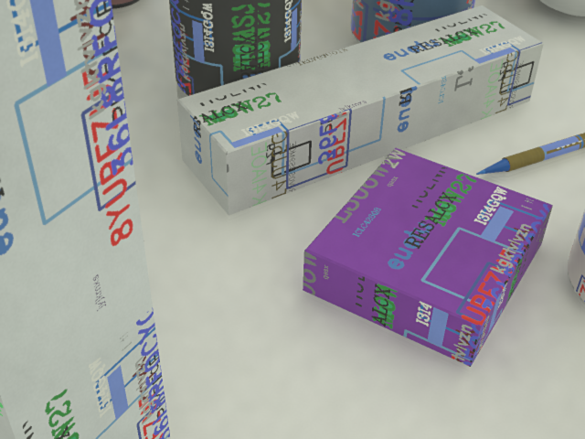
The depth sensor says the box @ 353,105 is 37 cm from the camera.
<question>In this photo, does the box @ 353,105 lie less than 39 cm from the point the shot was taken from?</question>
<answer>yes</answer>
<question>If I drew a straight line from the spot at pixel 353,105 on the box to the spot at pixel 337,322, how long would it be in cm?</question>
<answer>10 cm</answer>
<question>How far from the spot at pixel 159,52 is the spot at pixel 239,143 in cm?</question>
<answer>14 cm</answer>
